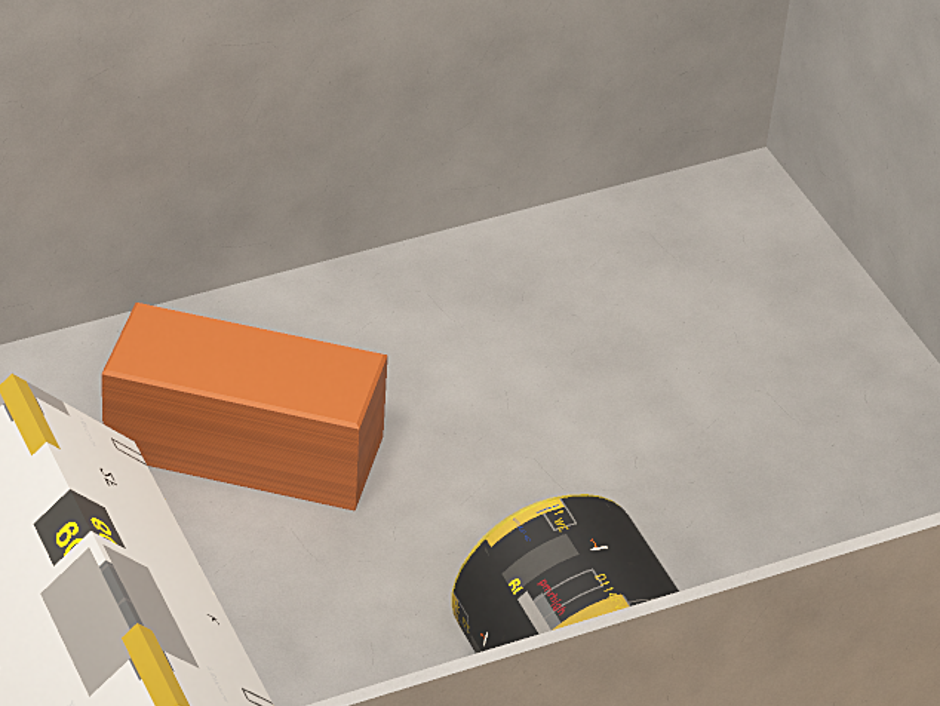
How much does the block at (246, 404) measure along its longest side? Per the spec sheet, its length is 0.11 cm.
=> I think there's been a mix-up: it looks like 0.111 m, not 0.11 cm.
